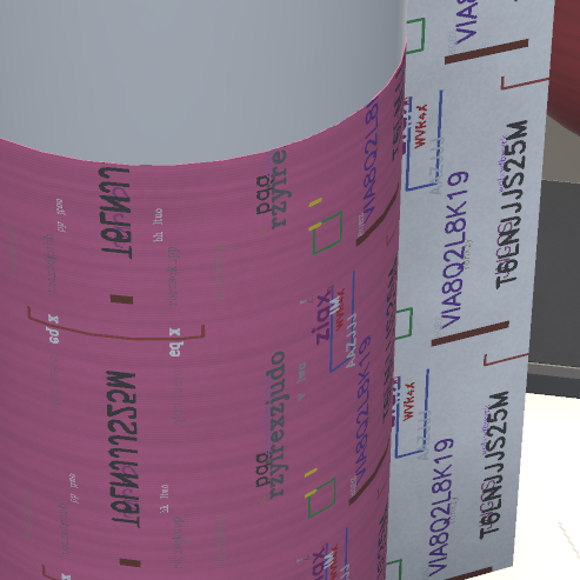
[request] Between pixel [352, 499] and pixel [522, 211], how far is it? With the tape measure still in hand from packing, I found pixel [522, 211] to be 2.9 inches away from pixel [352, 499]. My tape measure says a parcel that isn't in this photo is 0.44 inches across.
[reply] 2.9 inches
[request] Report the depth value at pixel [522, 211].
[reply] approx. 18.9 inches
